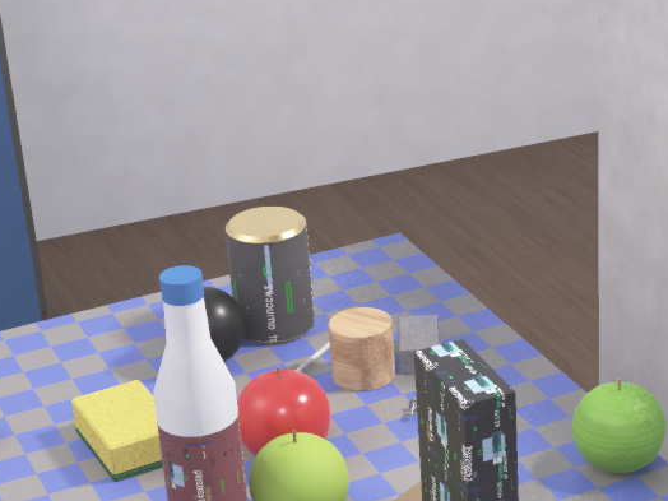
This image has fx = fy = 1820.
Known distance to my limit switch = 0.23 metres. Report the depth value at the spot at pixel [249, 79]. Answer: 3.79 metres
